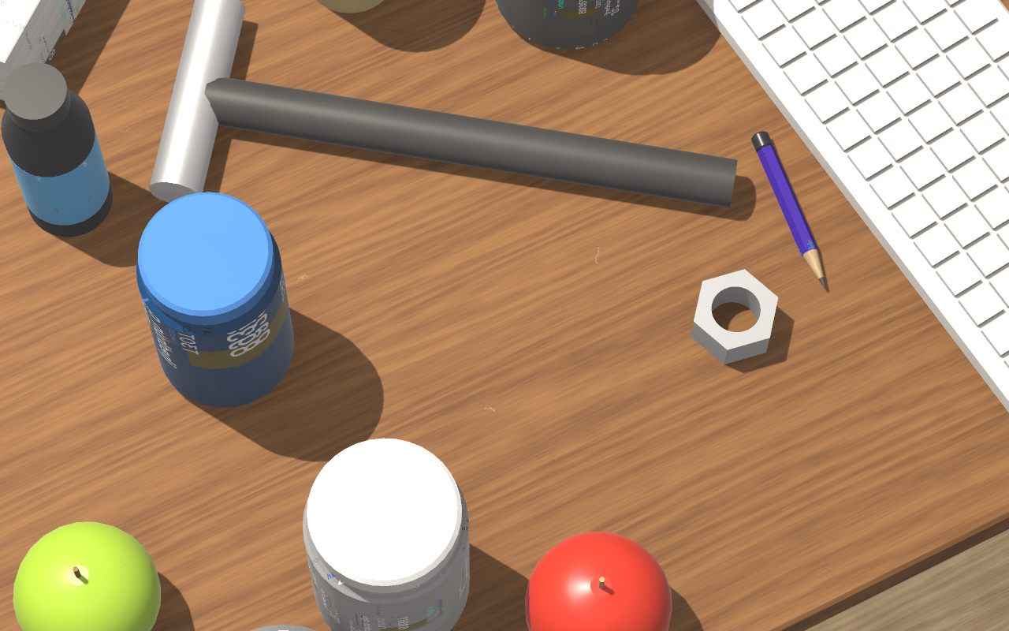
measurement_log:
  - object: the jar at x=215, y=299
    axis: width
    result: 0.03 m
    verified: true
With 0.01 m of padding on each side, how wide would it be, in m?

0.05 m

